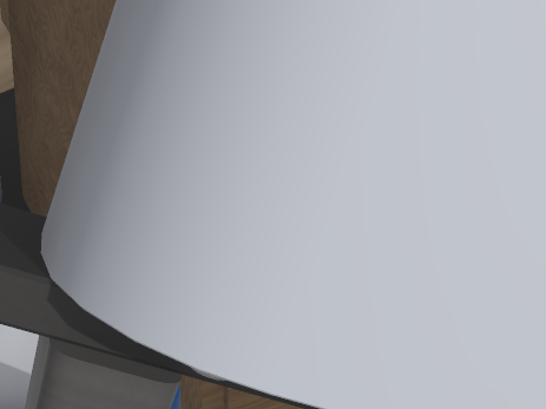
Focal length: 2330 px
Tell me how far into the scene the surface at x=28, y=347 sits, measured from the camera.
29.7 in

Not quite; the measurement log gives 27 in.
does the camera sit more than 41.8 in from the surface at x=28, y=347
nope

